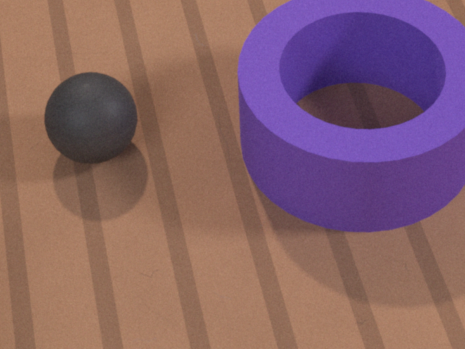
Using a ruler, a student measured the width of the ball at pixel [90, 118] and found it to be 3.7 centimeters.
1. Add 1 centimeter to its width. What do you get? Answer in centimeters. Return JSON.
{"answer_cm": 4.7}
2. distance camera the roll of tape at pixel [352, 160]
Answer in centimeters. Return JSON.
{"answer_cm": 44.9}
